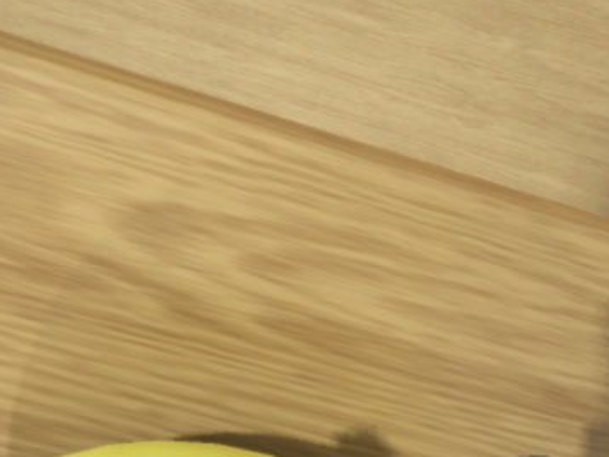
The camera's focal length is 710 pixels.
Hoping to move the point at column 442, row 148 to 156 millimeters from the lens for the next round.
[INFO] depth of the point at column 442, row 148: 969 millimeters
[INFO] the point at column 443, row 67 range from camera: 939 millimeters
